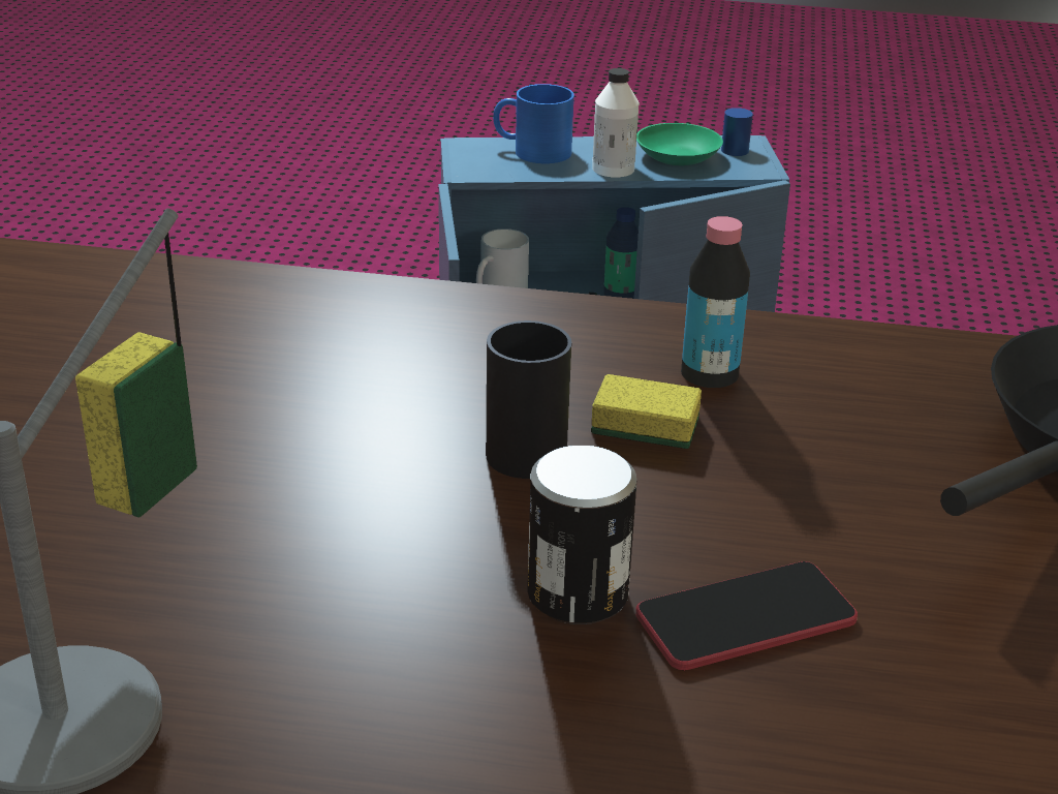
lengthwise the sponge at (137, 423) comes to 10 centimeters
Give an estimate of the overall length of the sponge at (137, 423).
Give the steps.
Actual span: about 10.0 cm, as given
Answer: 10.0 cm
